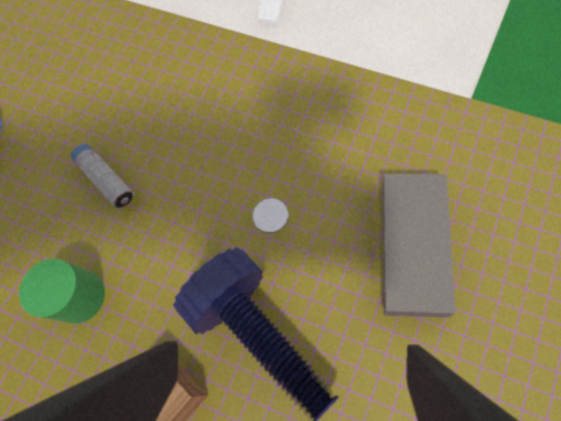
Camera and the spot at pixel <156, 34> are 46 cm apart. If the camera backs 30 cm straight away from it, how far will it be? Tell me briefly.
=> That comes to 76 cm.
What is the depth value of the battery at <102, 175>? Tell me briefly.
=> 39.8 cm from the camera.
